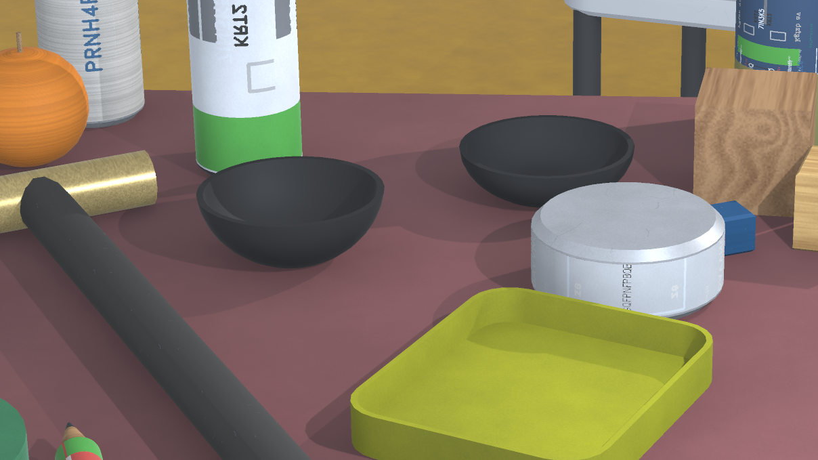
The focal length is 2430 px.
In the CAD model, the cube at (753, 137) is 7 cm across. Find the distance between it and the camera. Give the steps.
Actual size = 7.0 cm (given)
Edge pixels: (694, 139), (814, 145)
Apparent size = sqrt((814 - 694)^2 + (145 - 139)^2) = 120 px
Distance from the camera = focal length * actual size / apparent size = 2430 * 7.0 / 120 = 141.8 cm
